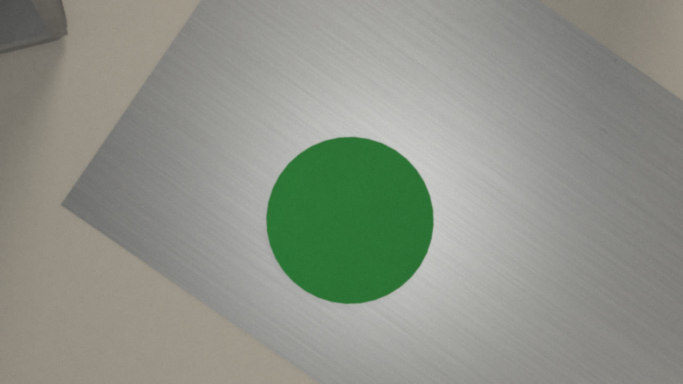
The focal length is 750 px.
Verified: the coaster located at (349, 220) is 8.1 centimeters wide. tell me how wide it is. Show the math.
Actual span ≈ 8.1 cm, as given
So the width is 8.1 cm.
